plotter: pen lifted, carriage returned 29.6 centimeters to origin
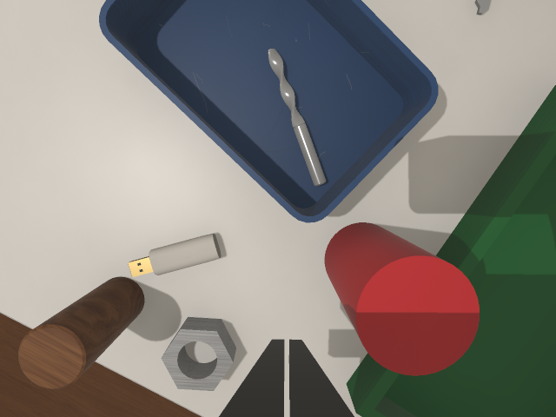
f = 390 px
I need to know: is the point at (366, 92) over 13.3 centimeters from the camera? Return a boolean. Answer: True
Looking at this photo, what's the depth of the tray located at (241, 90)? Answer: About 20 centimeters
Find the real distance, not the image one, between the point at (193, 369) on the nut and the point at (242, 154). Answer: About 11.8 centimeters
